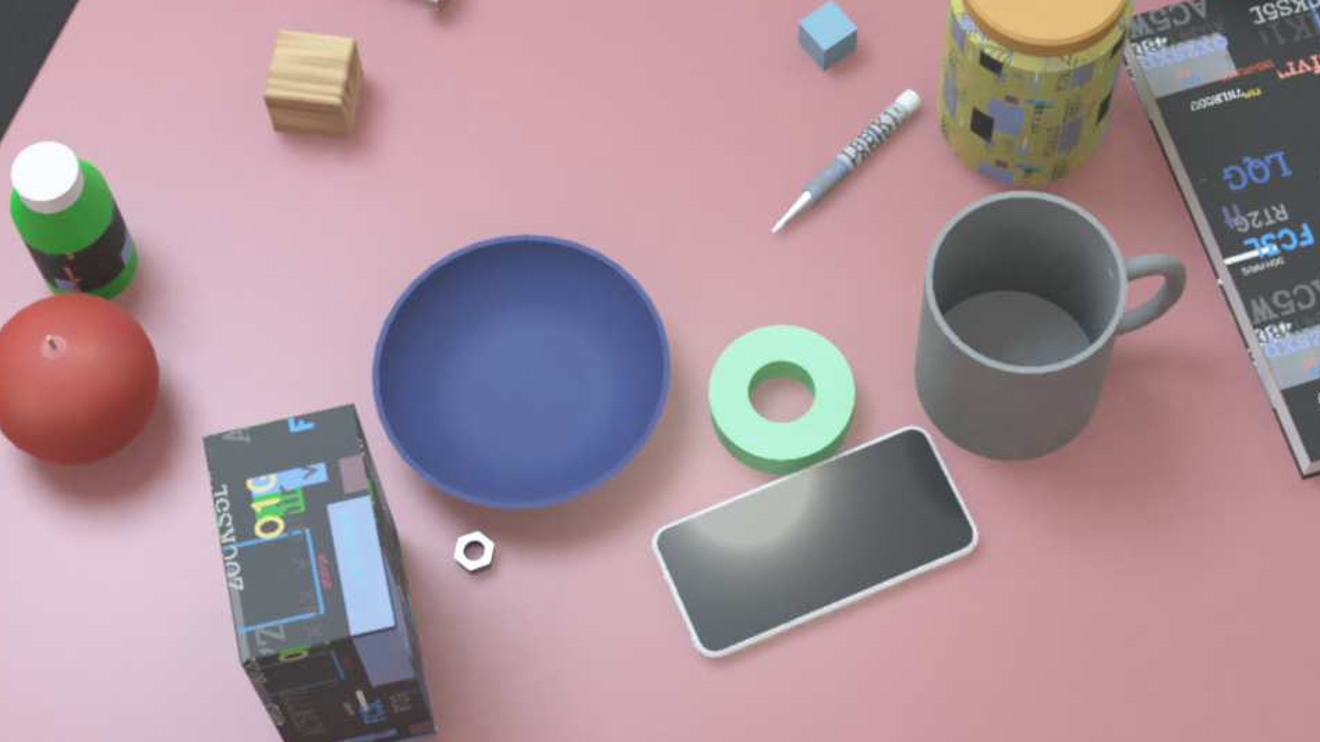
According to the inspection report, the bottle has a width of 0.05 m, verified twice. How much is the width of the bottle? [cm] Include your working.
Physical size ≈ 5.0 cm (from the question)
So the width is 5.0 cm.
